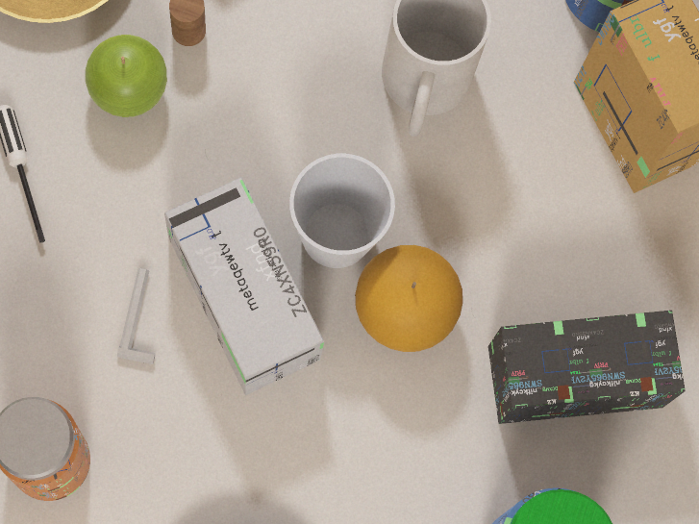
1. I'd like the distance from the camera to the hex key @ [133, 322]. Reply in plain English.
It's about 1.36 m away.
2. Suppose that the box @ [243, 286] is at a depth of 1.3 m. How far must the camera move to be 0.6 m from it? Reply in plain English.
That comes to 0.7 m.
